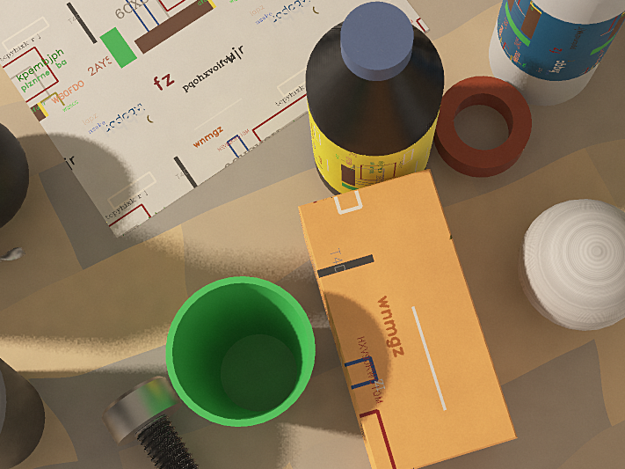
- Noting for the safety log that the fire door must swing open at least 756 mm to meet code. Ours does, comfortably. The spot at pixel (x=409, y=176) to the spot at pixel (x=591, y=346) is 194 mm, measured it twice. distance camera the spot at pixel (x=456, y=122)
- 847 mm
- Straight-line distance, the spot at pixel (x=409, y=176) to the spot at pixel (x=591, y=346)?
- 194 mm
